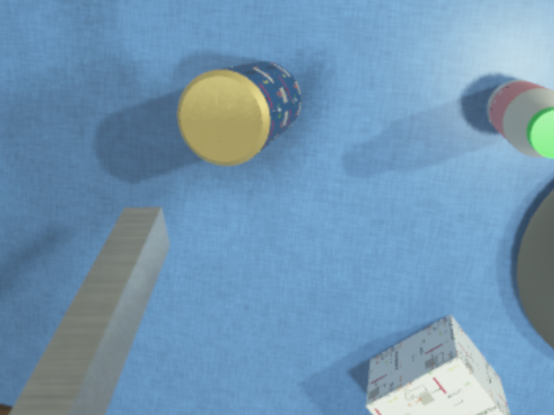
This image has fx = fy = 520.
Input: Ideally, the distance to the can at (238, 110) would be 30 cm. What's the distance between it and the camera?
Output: about 35 cm
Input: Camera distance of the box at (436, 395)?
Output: about 44 cm
